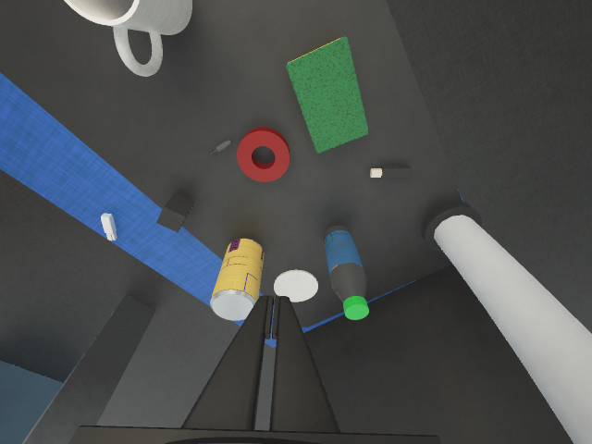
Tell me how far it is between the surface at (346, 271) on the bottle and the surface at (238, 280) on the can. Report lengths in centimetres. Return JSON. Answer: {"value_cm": 15.1}
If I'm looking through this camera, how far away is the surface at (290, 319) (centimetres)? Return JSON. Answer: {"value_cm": 11.9}
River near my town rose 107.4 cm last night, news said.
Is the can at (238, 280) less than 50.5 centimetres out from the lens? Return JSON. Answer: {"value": true}
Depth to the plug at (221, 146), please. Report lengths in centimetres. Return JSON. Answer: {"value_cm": 34.2}
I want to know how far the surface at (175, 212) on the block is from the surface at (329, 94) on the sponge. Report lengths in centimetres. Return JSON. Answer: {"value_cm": 25.8}
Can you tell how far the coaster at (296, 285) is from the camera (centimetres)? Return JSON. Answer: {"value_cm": 50.1}
